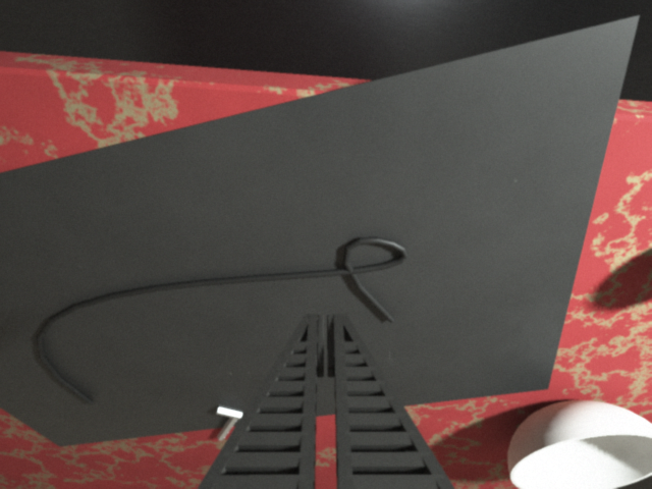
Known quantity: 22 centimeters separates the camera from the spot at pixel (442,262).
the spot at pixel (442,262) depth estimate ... 22 centimeters.
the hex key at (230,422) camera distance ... 33 centimeters.
